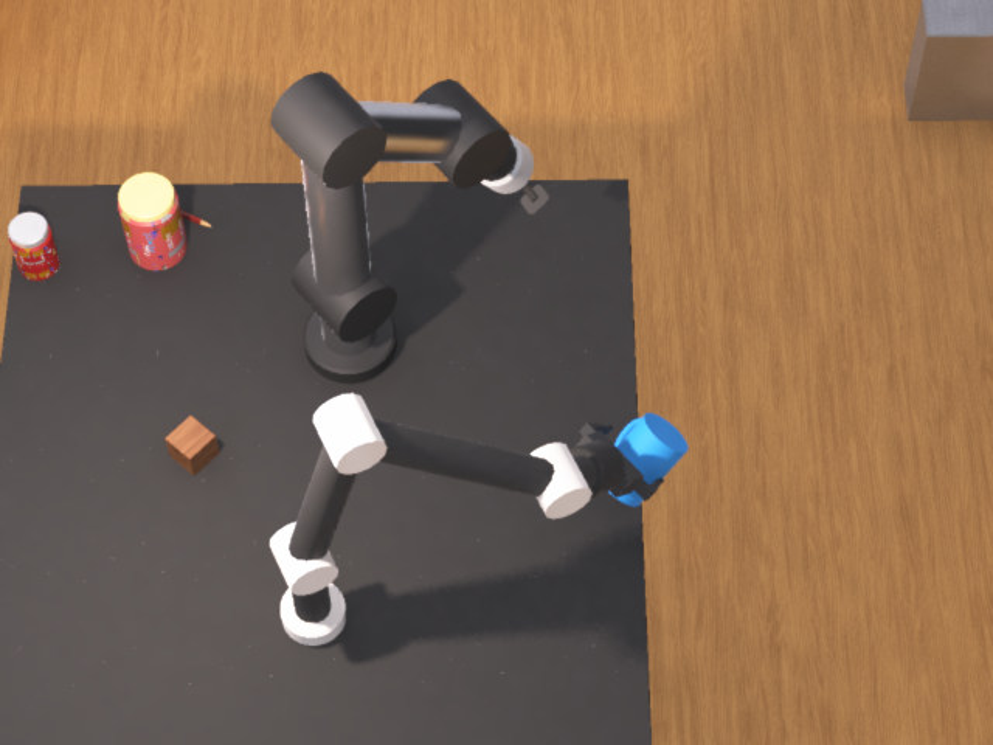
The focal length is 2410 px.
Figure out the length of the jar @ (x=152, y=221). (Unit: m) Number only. 0.15
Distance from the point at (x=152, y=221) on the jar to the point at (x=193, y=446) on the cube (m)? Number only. 0.35
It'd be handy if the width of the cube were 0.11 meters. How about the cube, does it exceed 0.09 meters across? no
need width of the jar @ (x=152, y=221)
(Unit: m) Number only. 0.08
